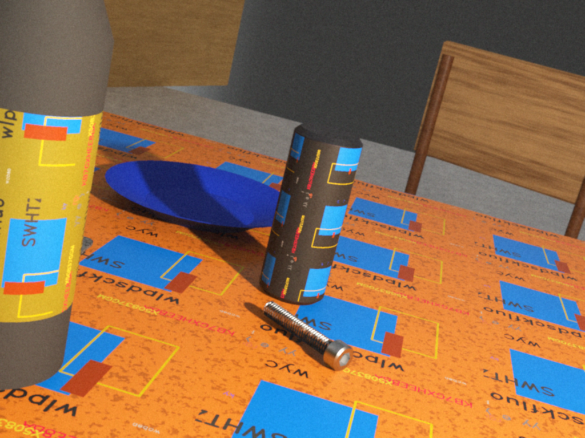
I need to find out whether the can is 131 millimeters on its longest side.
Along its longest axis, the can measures 139 millimeters.
